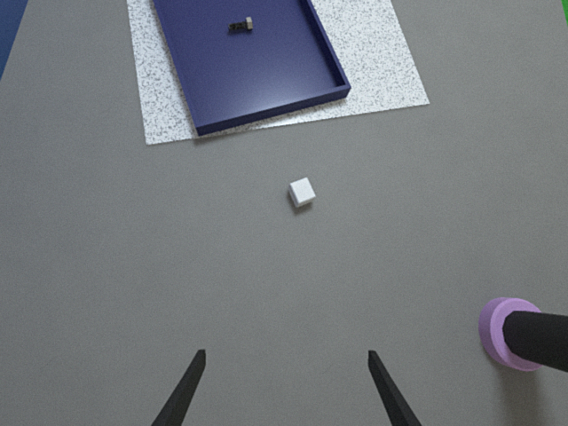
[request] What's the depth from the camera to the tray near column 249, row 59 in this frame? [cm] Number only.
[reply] 43.5
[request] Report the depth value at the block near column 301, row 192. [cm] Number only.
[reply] 37.4
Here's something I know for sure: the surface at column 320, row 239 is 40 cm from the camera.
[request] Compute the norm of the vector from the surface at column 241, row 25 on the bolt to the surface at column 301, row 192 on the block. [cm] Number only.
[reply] 30
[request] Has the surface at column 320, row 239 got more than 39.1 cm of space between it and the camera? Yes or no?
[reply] Yes.
